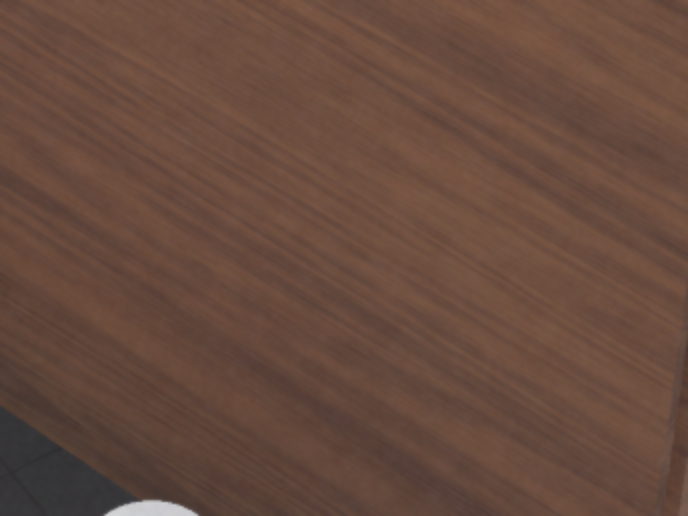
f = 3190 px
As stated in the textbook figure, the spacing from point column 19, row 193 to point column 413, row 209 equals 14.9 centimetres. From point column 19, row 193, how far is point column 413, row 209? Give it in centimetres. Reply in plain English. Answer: Based on your figure, 14.9 centimetres.
